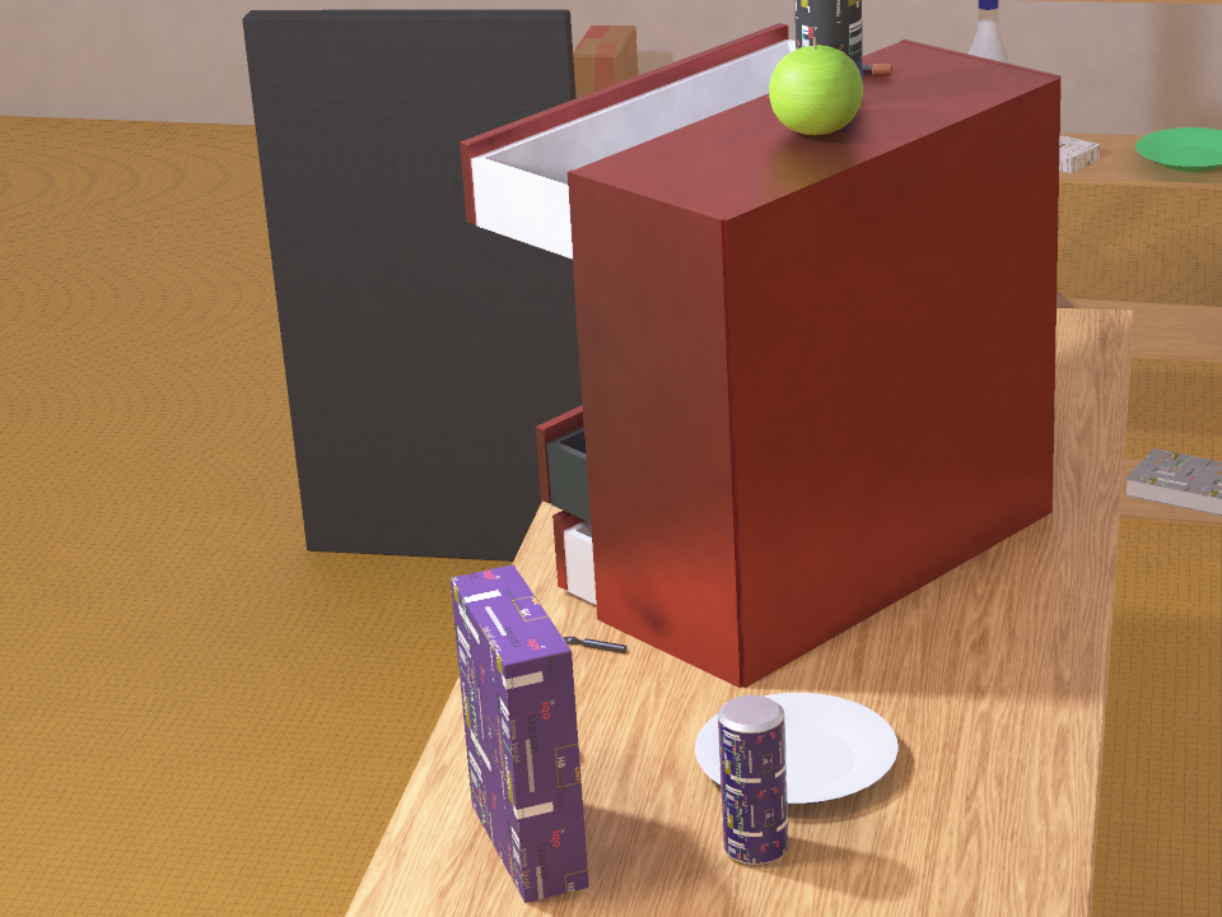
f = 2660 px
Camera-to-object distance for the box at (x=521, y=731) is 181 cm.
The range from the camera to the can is 185 cm.
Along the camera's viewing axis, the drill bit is 217 cm out.
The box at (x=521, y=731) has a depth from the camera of 181 cm.
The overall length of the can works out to 12 cm.
